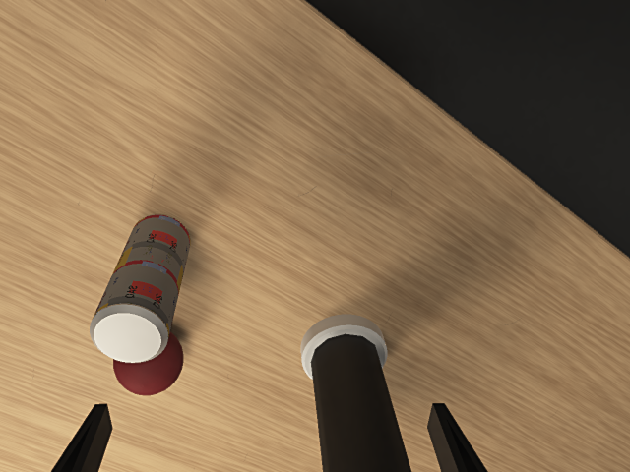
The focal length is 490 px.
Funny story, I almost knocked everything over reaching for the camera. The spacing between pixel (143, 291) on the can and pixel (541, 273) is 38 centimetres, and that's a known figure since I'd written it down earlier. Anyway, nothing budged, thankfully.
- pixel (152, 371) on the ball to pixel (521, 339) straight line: 38.4 centimetres
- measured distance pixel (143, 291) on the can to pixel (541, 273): 38 centimetres
